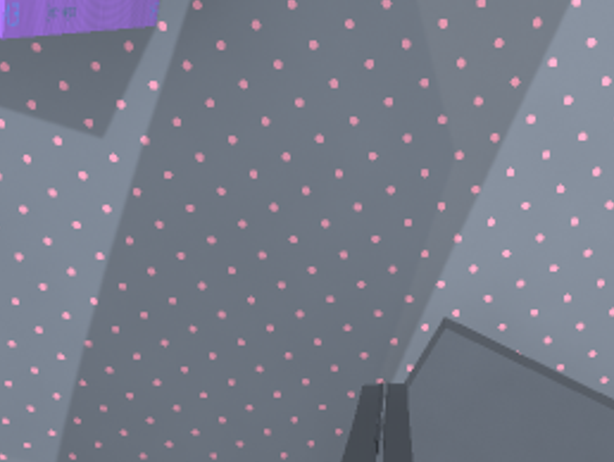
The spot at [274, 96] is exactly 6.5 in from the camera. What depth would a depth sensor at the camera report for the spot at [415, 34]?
6.1 in

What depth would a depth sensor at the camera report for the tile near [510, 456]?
7 in

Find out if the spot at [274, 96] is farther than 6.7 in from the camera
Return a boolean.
false

